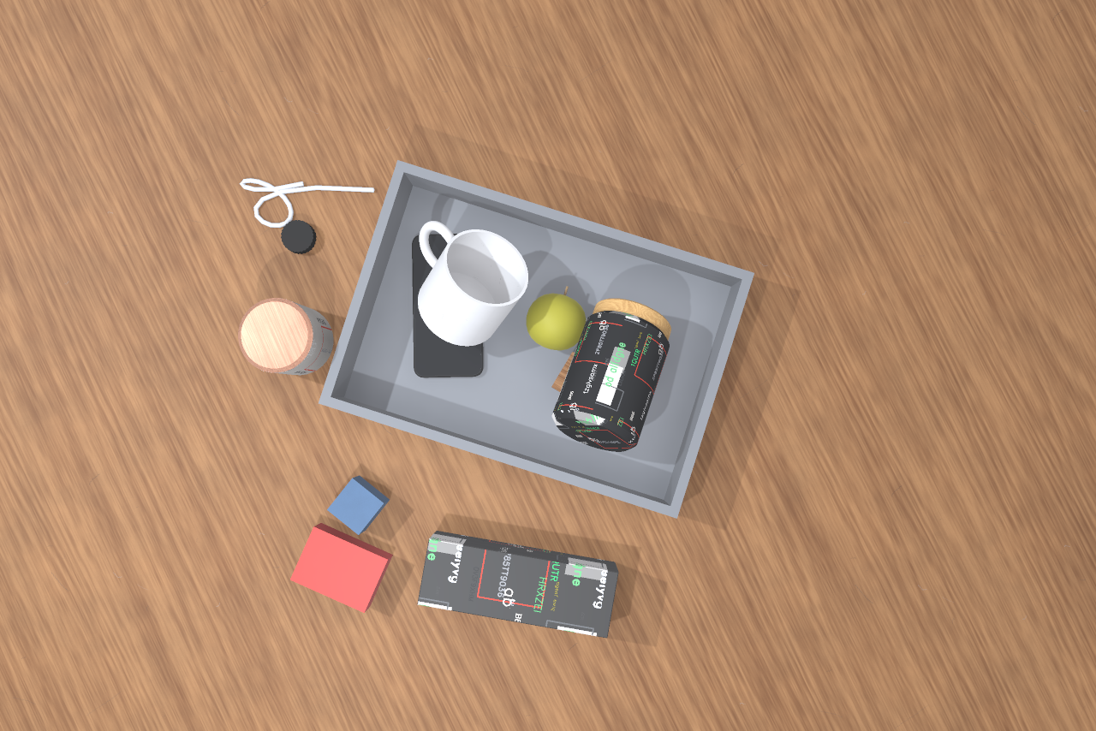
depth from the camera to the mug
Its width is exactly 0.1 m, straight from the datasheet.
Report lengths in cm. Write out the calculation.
True size ≈ 10.0 cm (given)
Edge pixels: (424, 282), (527, 284)
Size in pixels = √((527 − 424)² + (284 − 282)²) = 103 px
Focal length ≈ 1120 px
Depth = focal length × true size ÷ size in pixels = 1120 × 10.0 ÷ 103 = 108.7 cm
